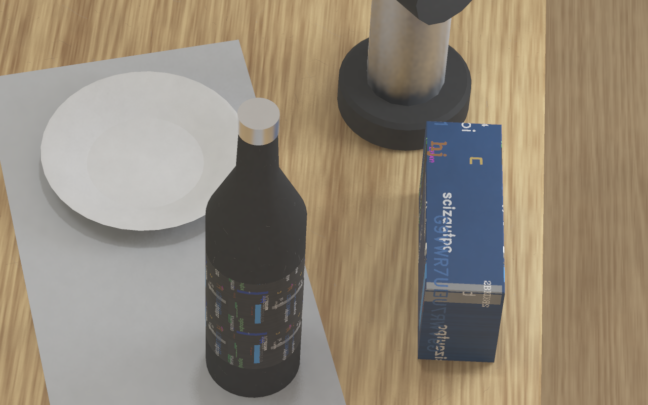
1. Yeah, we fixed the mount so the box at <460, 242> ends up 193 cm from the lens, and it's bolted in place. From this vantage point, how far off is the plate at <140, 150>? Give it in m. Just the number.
2.09
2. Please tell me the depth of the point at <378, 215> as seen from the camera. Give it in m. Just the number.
2.07
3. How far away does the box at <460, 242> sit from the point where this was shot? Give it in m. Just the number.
1.93
